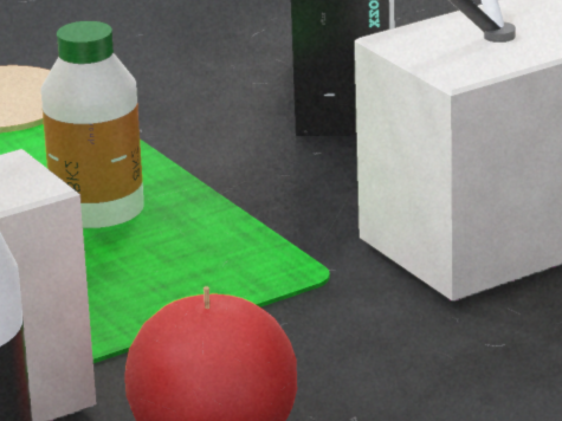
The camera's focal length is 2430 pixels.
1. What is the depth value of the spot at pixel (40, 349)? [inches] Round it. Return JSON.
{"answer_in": 45}
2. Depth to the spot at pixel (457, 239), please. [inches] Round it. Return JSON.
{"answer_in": 49}
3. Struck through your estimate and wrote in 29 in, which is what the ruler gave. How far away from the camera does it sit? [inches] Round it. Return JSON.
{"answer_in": 29}
